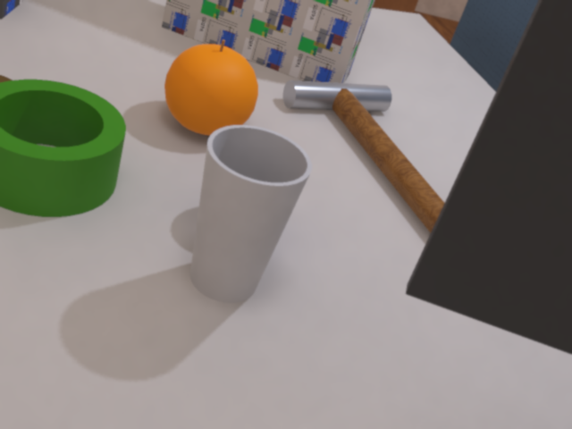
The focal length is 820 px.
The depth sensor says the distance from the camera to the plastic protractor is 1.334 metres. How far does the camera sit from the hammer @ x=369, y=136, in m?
0.753 metres

